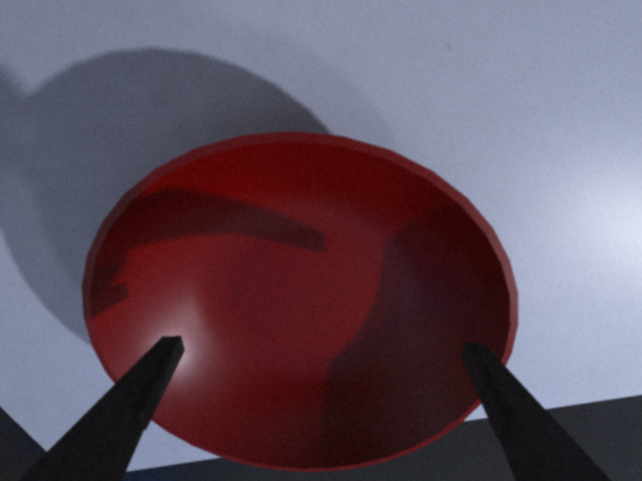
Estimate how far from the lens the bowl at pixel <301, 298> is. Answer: about 17.6 centimetres
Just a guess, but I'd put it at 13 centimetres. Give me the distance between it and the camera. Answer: about 17.6 centimetres
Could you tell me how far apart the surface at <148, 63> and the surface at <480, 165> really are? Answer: about 14.2 centimetres
